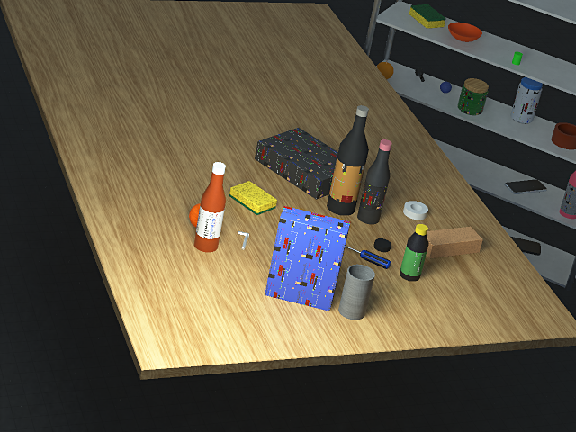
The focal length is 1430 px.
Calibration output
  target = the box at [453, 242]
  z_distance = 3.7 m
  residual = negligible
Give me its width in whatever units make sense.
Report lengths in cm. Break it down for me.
Distance ≈ 370.0 cm, as given
Edge pixels: (452, 229), (455, 255)
Span in the image = sqrt((455 - 452)^2 + (255 - 229)^2) = 26 px
Real span = distance * span in the image / focal length = 370.0 * 26 / 1430 = 6.7 cm
